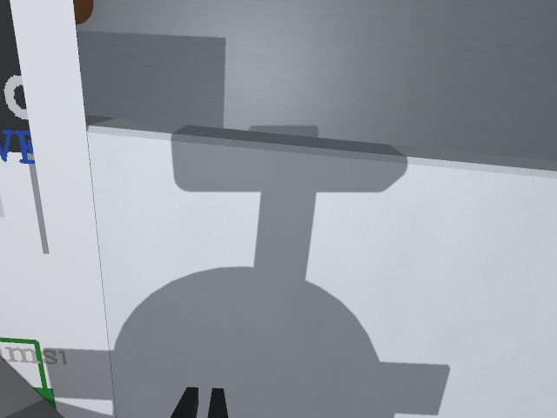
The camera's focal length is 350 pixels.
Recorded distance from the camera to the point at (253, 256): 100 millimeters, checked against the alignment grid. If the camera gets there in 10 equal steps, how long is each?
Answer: 10 millimeters
